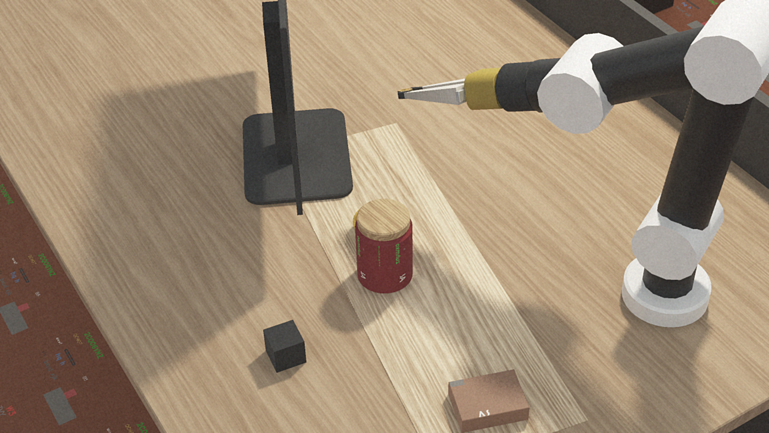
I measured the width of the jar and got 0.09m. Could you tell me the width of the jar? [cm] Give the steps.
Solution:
True size ≈ 9.0 cm, as given
There's nothing to calculate: the width is 9.0 cm.
